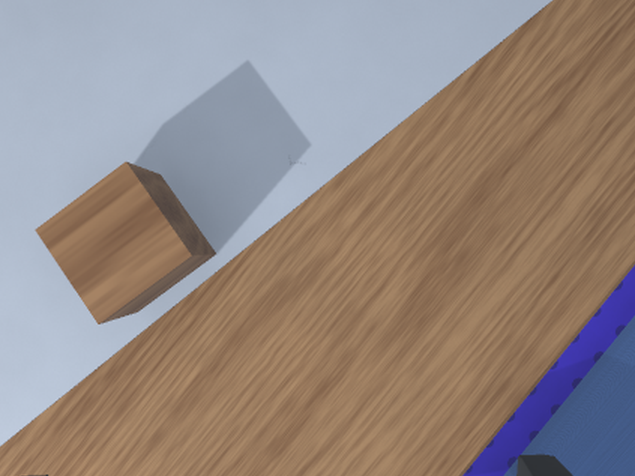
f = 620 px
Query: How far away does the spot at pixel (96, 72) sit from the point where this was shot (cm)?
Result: 28
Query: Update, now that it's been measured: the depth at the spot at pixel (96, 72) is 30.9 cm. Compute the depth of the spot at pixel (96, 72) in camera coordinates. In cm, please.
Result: 30.9
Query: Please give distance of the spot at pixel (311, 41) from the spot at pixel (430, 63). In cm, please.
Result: 5.9
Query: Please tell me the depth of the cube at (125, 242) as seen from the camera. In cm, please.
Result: 25.7
